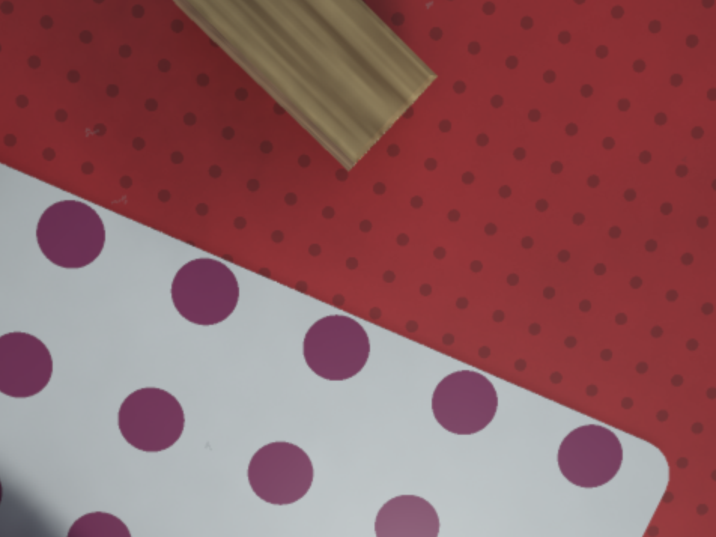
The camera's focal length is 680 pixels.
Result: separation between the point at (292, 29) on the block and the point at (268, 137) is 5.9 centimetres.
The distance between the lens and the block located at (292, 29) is 21.1 centimetres.
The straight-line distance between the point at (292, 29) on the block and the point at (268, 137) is 5.9 centimetres.
